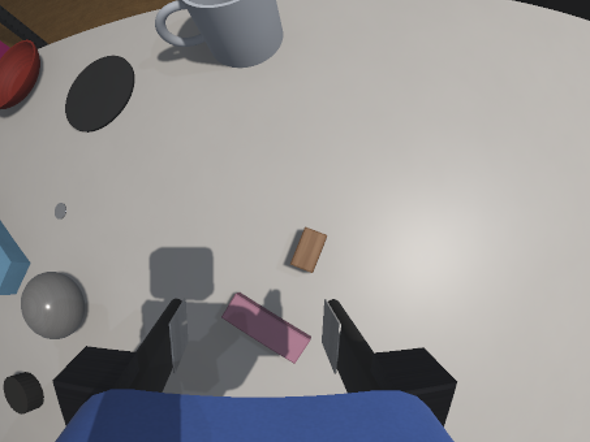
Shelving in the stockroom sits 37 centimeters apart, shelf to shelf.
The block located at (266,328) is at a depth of 26 centimeters.
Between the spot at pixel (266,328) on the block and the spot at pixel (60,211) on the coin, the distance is 25 centimeters.
